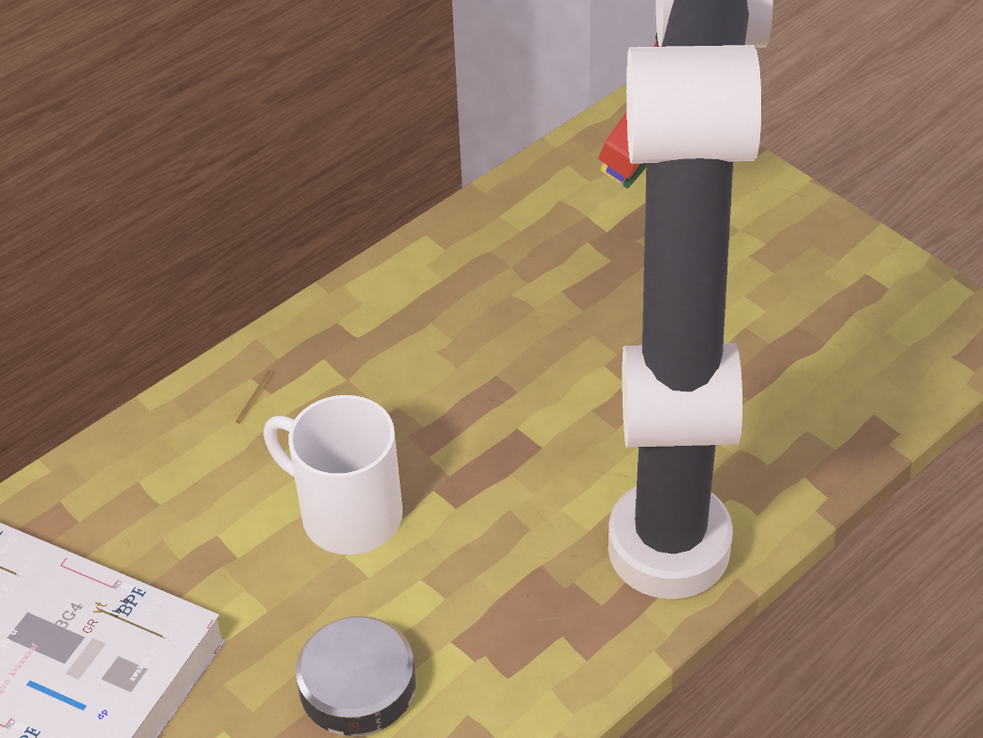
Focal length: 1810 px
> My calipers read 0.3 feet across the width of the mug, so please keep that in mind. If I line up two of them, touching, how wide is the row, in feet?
0.6
